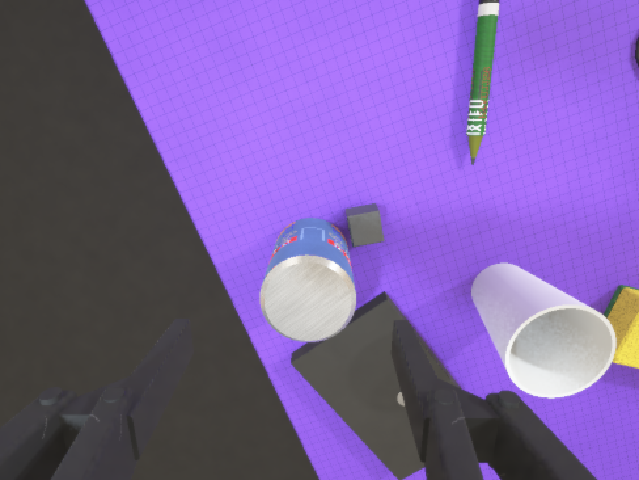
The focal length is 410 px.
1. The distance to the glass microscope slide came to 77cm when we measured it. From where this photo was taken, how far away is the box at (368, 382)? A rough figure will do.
The distance between the lens and the box at (368, 382) is 44cm.
